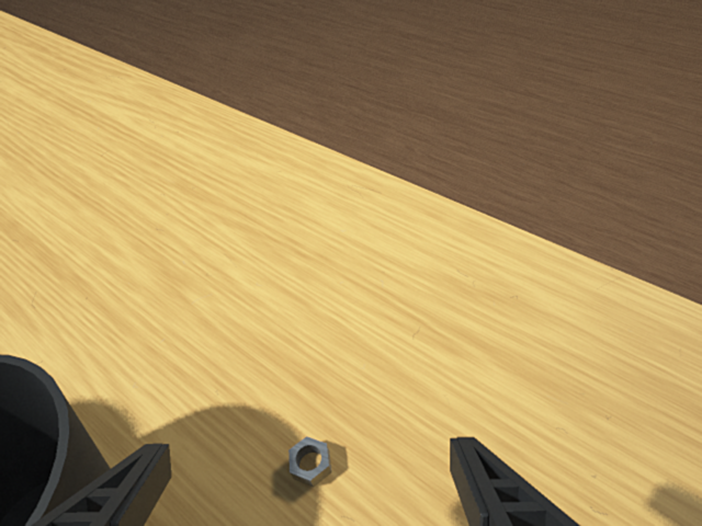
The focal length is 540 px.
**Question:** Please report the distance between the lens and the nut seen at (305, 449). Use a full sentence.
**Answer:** Relative to the camera, the nut seen at (305, 449) sits at a depth of 226 millimetres.

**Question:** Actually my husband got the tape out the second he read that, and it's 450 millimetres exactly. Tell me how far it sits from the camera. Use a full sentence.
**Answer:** The depth of the nut seen at (305, 449) is 450 millimetres.

